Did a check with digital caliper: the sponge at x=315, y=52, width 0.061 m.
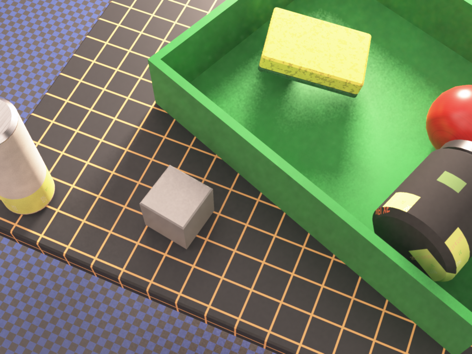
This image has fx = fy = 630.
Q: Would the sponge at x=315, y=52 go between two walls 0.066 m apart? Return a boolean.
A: True
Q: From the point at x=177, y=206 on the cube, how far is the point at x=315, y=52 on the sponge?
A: 0.184 m
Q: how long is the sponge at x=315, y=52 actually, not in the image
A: 0.091 m
